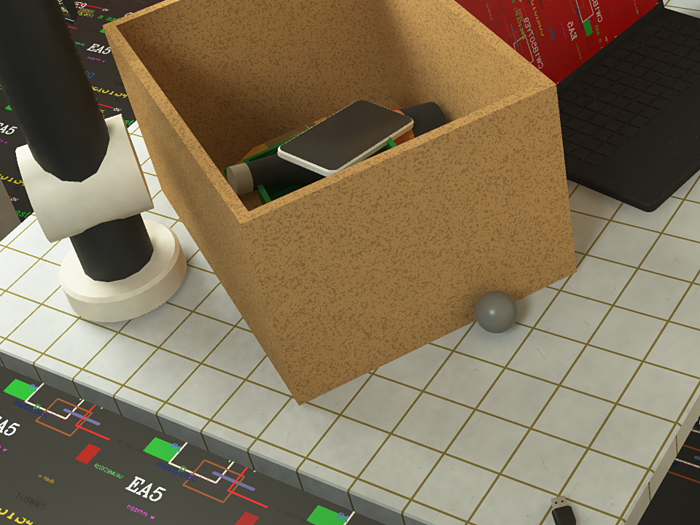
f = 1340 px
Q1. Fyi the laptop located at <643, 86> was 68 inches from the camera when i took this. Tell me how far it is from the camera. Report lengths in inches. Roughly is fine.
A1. 68 inches

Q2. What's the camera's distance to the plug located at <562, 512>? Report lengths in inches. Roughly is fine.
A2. Roughly 50 inches

